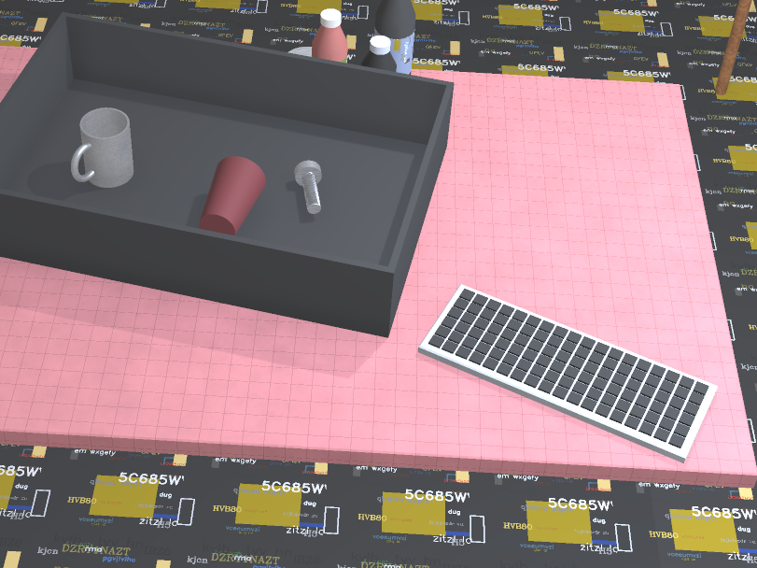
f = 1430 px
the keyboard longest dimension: 36 cm.
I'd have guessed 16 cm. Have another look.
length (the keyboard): 36 cm.
